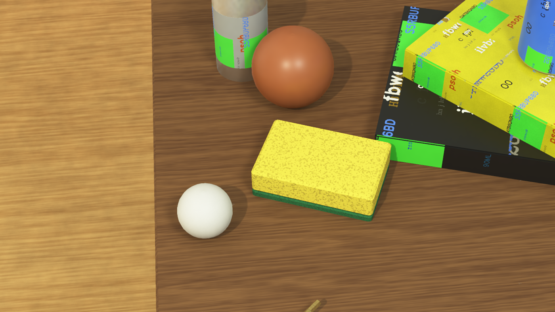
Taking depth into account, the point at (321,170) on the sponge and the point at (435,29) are 164mm apart.
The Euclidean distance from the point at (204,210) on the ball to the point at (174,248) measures 43mm.
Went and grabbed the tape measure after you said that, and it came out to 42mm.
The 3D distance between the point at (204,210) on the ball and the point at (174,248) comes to 42mm.
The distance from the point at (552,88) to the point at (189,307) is 312mm.
